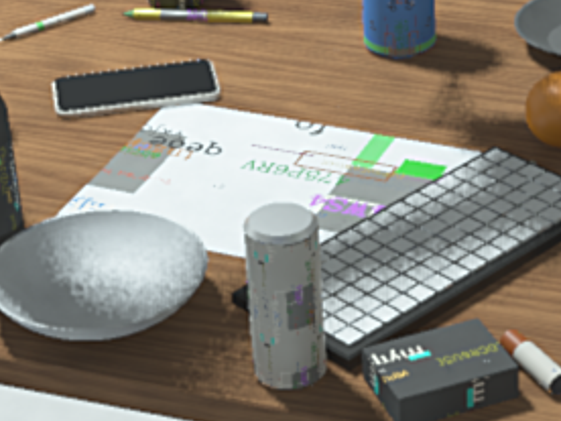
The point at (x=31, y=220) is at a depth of 5.7 ft.
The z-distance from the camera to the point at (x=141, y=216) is 5.5 ft.
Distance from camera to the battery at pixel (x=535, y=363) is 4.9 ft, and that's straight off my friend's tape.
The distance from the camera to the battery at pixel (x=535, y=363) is 4.9 ft.
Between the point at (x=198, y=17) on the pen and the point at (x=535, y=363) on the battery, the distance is 2.2 ft.
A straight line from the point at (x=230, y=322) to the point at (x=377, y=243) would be 0.5 ft long.
